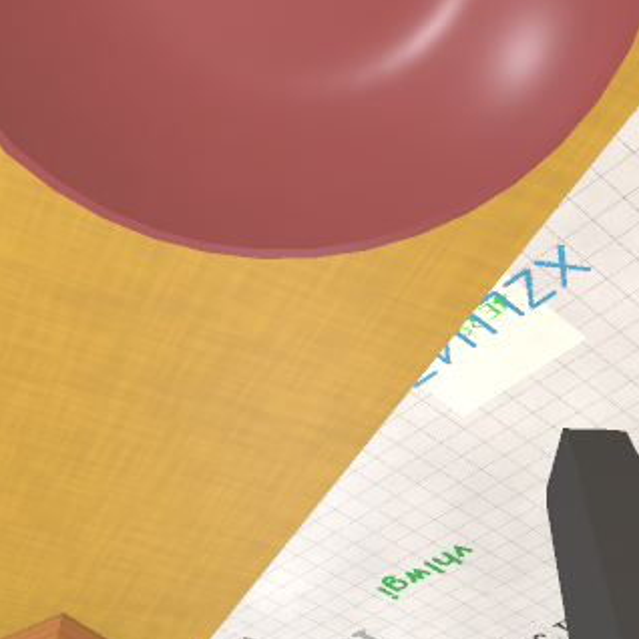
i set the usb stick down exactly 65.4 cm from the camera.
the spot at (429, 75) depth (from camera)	23.2 cm
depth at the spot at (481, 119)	22.9 cm
